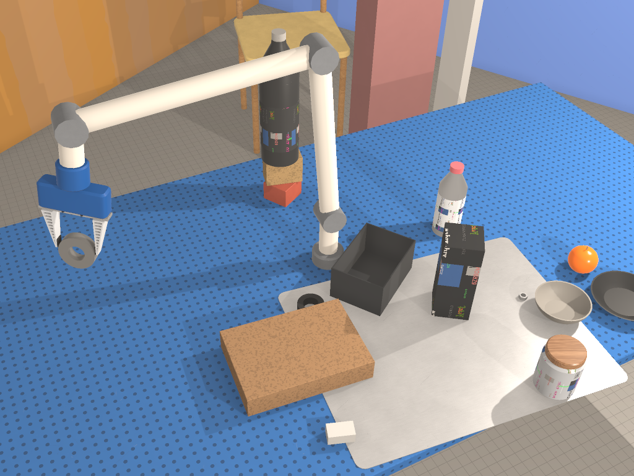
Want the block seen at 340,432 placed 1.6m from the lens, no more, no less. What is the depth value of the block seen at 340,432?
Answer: 1.24m
